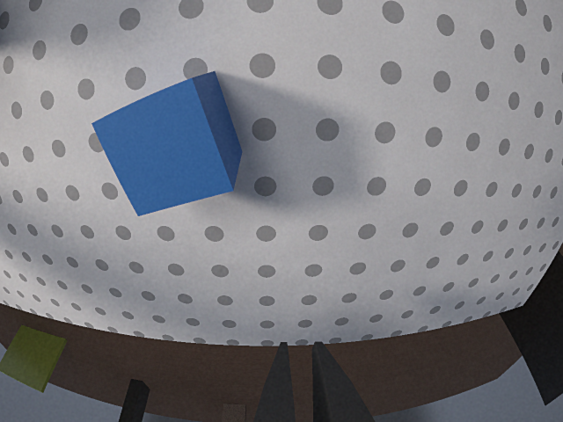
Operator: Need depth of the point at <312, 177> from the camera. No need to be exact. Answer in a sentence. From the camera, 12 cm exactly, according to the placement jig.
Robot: The depth is 12 cm.
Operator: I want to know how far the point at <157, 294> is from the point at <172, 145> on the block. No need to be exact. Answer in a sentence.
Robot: I get 12 cm.
